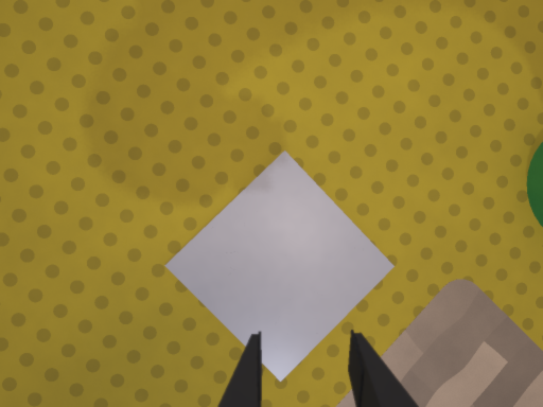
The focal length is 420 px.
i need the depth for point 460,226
293 millimetres.
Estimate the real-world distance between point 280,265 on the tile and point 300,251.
16 millimetres.
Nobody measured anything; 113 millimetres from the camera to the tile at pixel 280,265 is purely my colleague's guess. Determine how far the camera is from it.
278 millimetres.
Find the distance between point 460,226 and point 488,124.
74 millimetres.
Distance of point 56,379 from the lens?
266 millimetres.
